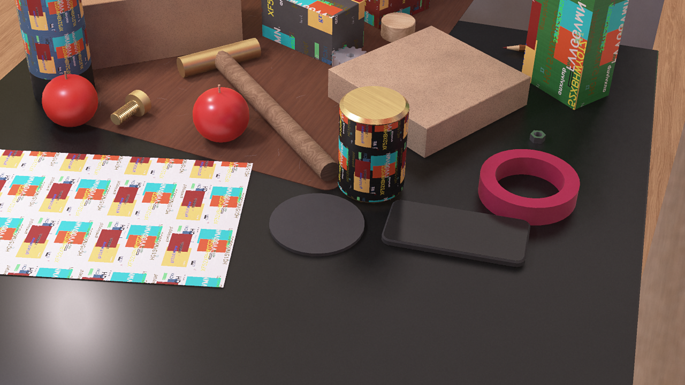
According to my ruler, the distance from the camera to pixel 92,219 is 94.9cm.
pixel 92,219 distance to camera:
94.9cm
